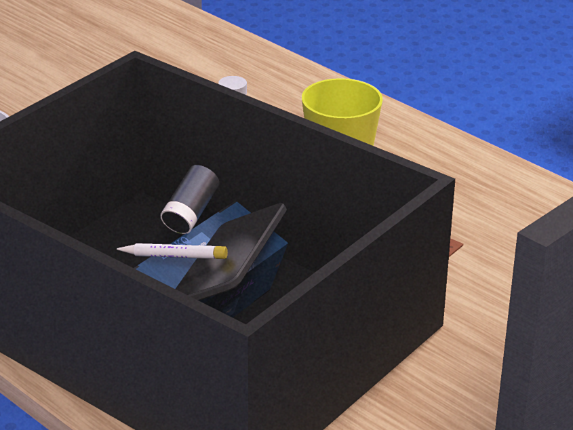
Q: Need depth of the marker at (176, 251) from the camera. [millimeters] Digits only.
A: 1376
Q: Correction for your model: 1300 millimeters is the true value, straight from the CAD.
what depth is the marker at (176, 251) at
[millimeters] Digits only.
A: 1300
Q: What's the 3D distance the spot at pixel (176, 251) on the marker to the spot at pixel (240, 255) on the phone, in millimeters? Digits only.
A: 57
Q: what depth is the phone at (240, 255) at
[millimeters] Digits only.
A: 1285
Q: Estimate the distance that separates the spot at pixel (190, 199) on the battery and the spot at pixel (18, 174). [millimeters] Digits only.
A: 176
